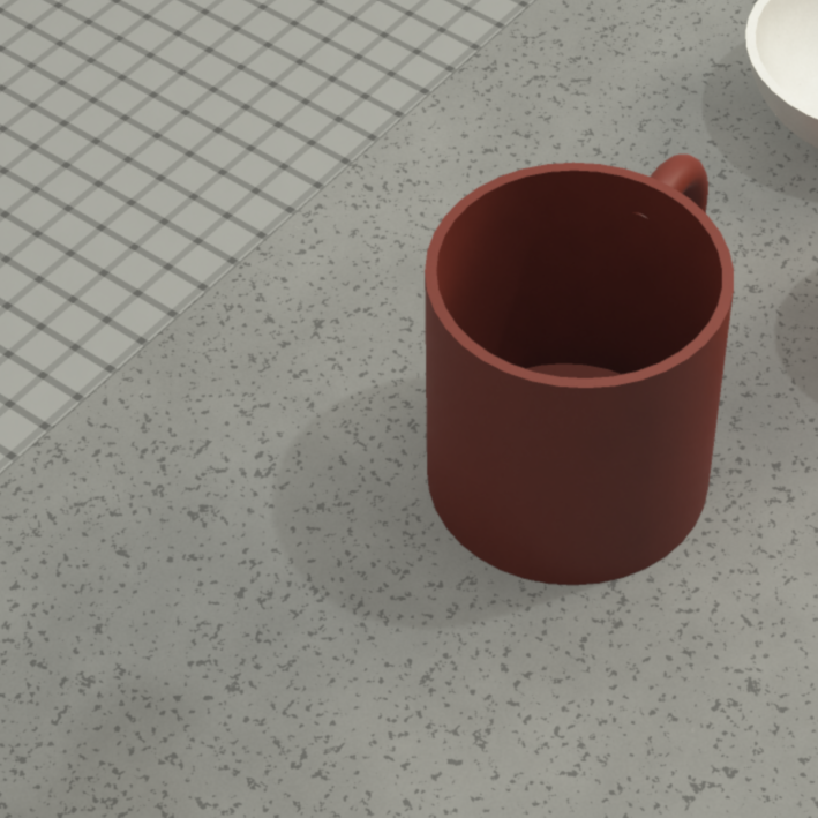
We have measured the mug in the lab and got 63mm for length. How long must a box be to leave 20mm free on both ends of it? 103mm.
